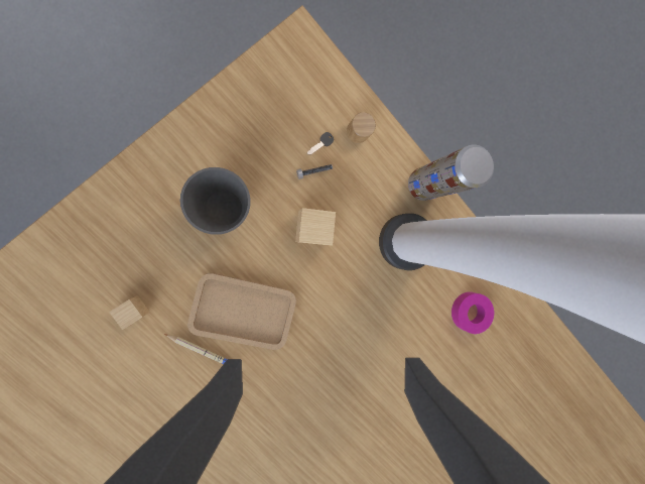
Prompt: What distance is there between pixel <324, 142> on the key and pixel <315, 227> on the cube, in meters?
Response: 0.139

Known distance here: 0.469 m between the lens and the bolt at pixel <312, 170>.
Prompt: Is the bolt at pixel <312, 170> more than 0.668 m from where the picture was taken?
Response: no

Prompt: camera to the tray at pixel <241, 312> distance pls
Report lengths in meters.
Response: 0.459

